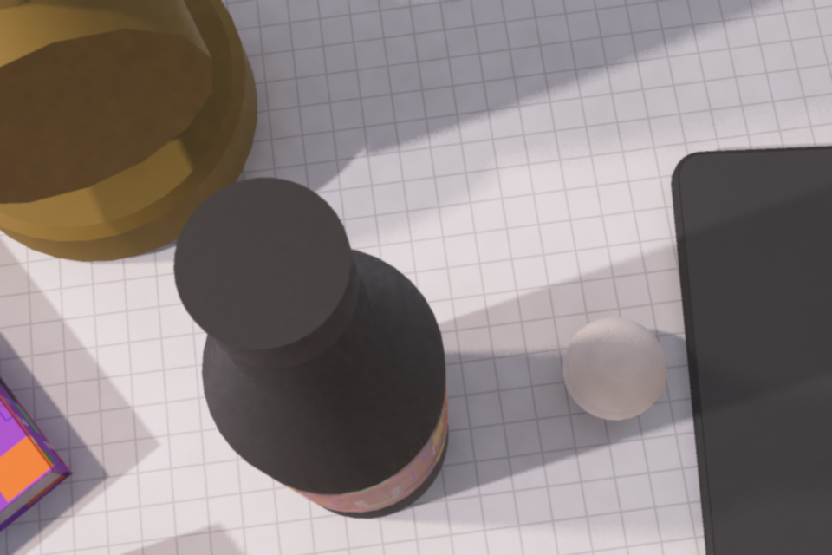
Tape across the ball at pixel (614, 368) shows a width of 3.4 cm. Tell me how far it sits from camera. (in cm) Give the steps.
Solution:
True span ≈ 3.4 cm (your figure)
Edges: (563, 368), (666, 368)
Apparent span = 666 - 563 = 103 px
Focal length ≈ 1160 px
Distance = focal length × true span / apparent span = 1160 × 3.4 / 103 = 38.3 cm
